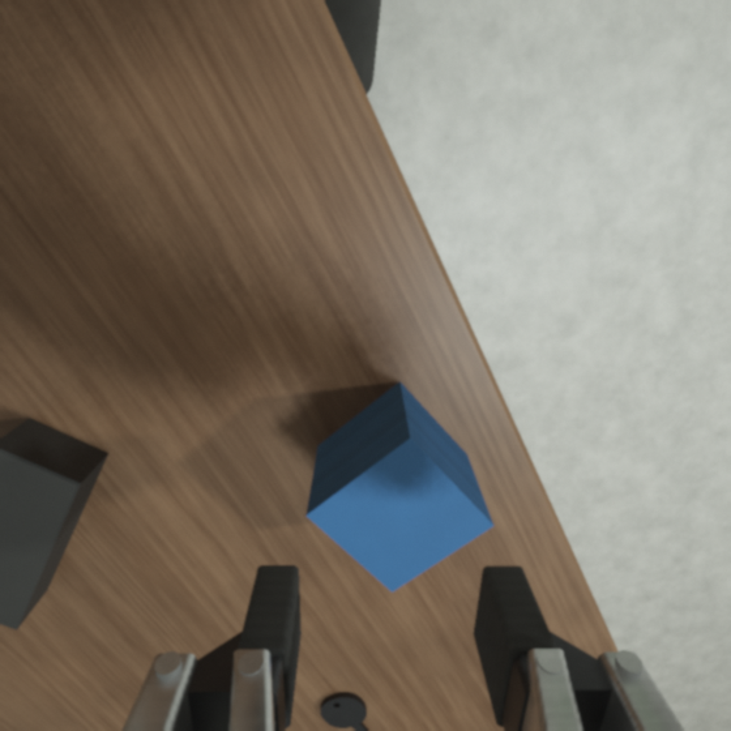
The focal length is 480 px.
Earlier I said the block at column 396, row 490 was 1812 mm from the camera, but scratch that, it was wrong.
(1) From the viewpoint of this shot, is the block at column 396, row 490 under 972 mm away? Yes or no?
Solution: yes
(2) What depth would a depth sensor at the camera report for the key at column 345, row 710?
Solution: about 268 mm
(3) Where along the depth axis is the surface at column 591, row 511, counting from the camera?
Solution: about 1316 mm
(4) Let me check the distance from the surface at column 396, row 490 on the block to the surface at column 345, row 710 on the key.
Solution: about 185 mm
